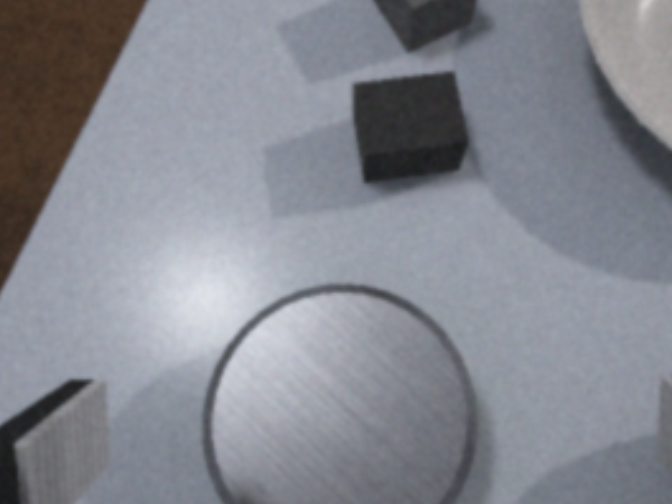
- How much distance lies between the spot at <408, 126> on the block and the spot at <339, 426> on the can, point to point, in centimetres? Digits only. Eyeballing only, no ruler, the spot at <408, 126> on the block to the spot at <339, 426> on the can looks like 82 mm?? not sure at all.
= 10.8
